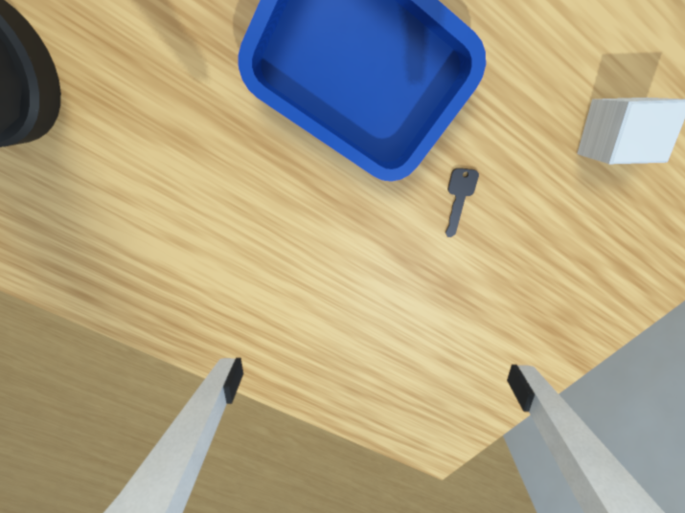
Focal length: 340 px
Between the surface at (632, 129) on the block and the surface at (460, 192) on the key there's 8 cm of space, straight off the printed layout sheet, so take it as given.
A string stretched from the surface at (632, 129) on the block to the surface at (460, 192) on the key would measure 8 cm.
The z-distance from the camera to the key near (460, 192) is 20 cm.
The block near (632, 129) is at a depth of 16 cm.
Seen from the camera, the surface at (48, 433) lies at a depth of 149 cm.
